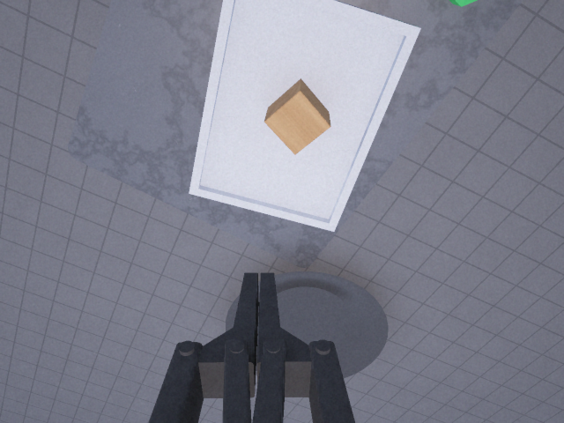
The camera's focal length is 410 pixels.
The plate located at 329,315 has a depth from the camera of 46.4 centimetres.
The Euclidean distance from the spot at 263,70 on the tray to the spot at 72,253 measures 29 centimetres.
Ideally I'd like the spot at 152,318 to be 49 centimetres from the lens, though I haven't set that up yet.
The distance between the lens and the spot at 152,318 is 48.9 centimetres.
